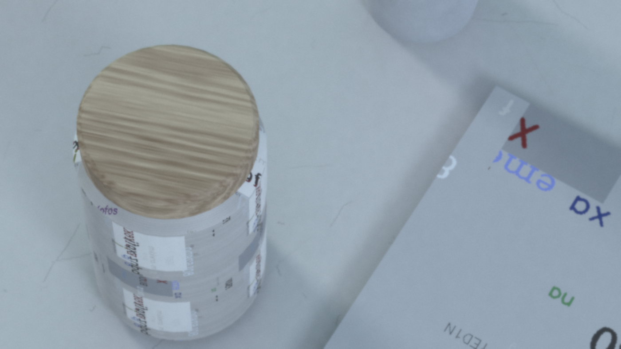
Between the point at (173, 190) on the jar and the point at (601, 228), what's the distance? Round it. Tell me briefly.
Roughly 20 centimetres.
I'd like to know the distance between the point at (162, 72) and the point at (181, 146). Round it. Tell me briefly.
3 centimetres
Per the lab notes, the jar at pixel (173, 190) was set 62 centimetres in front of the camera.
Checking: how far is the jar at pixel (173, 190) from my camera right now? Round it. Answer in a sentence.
The depth is 62 centimetres.
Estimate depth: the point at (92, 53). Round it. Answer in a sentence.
That's 78 centimetres.
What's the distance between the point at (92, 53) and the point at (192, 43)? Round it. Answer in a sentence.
It comes to 4 centimetres.
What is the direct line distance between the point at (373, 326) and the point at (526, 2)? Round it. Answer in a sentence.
I get 17 centimetres.
